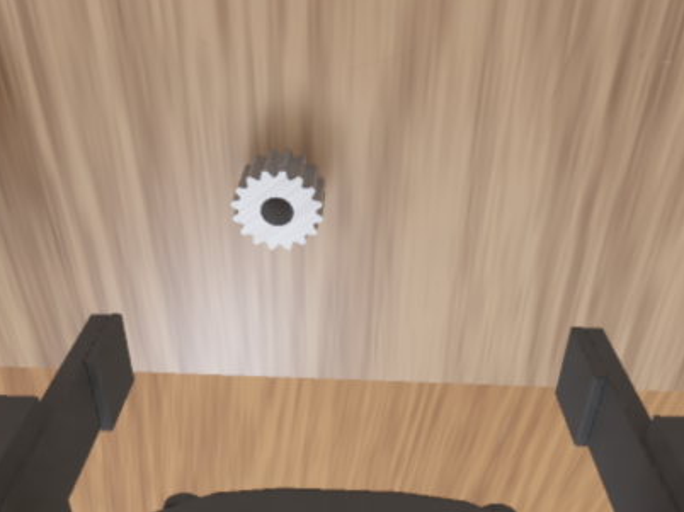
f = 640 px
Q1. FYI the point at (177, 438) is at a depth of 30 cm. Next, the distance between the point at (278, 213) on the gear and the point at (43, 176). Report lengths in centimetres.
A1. 8.5cm

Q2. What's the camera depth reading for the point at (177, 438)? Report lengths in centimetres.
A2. 30cm

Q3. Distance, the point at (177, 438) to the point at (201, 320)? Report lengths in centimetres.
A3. 7.5cm

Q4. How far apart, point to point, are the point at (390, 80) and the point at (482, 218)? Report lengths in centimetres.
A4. 6.1cm

